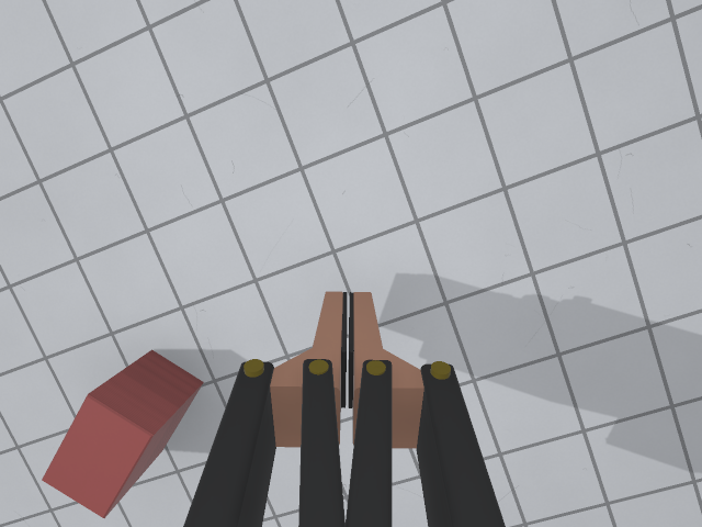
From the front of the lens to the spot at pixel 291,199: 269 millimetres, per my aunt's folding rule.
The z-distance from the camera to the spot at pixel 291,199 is 269 millimetres.
